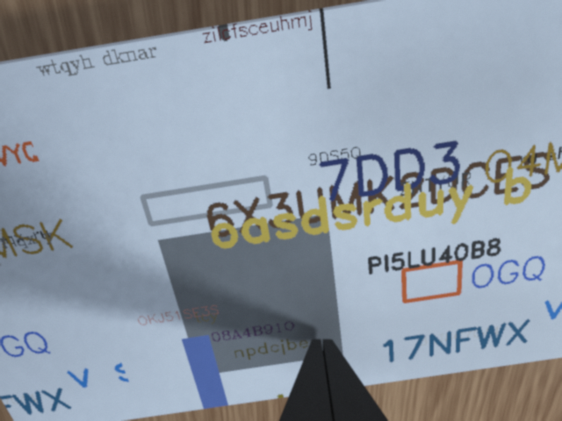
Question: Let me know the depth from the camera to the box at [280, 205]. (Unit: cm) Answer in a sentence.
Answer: The box at [280, 205] sits 10.7 cm from the camera.

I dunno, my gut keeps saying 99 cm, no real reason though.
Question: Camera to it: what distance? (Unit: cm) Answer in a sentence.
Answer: The distance from the camera to the box at [280, 205] is 10.7 cm.

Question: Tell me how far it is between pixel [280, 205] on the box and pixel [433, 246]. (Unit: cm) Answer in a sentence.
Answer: Pixel [280, 205] on the box and pixel [433, 246] are 5.5 cm apart.

